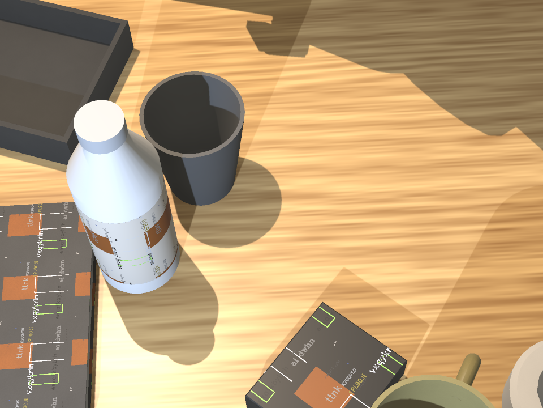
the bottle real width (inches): 2.3
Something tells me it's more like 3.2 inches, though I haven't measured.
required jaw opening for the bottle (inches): 2.3
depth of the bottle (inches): 23.5
